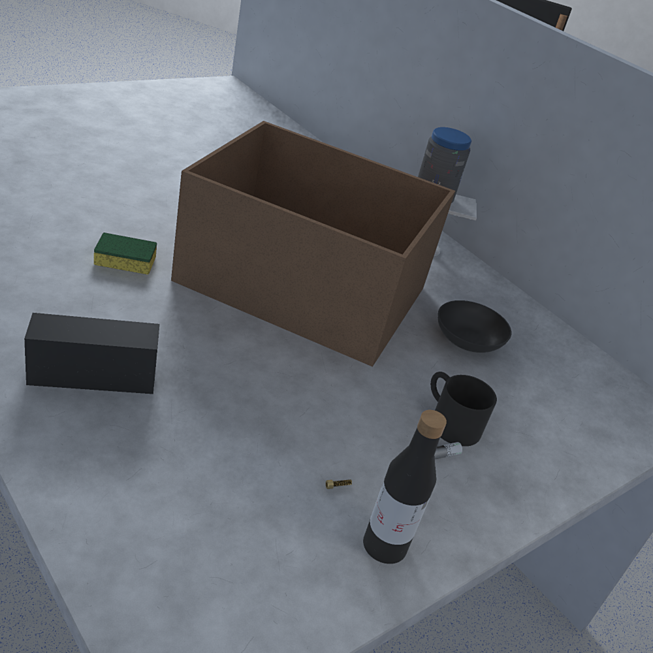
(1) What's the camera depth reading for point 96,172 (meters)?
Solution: Around 1.664 m
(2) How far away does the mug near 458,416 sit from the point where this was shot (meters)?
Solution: Around 1.17 m
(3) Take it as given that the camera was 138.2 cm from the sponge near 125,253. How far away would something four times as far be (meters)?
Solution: 5.528 m
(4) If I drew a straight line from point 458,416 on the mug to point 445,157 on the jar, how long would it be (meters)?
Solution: Around 0.582 m
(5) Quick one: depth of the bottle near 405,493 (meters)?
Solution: Around 0.919 m
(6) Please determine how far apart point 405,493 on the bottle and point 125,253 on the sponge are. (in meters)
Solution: Around 0.727 m
